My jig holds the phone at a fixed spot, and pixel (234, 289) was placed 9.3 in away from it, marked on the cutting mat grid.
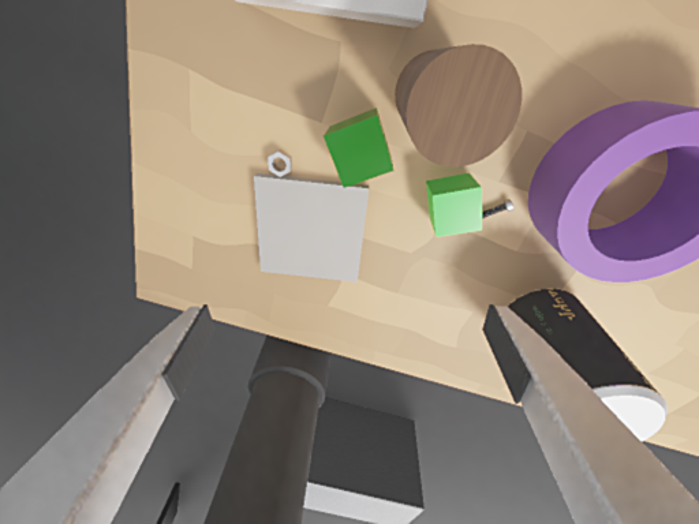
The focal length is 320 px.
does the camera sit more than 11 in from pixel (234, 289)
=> No.
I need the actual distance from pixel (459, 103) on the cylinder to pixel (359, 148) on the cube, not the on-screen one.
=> Around 2.2 in.
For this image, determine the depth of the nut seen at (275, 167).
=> Around 7.2 in.
